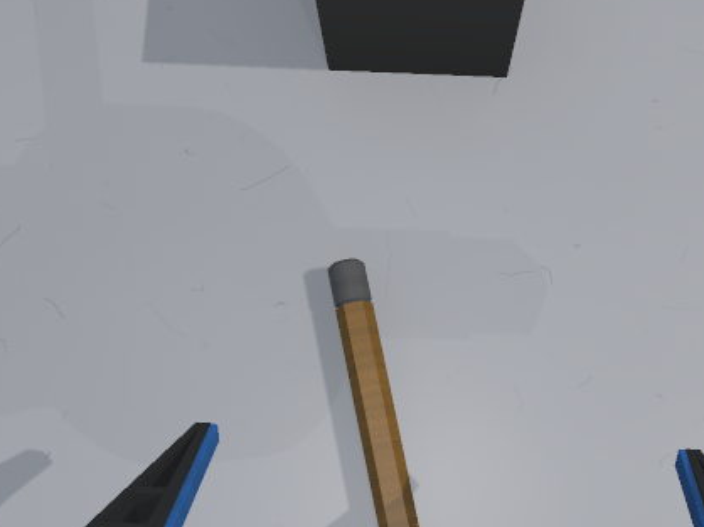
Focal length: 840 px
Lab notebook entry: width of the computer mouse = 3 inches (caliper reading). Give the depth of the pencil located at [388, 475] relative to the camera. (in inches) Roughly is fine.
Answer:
8 inches.
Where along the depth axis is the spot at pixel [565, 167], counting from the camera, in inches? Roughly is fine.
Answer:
9 inches.
